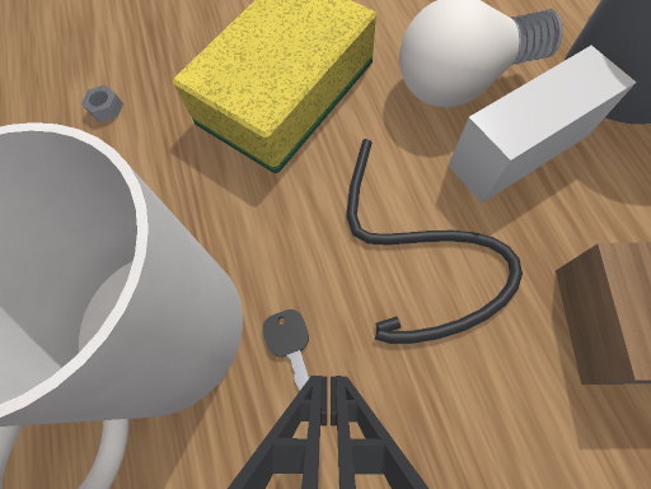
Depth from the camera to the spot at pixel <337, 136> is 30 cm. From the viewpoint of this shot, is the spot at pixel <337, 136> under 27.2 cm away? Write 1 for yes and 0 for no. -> 0
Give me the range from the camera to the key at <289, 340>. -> about 24.3 cm
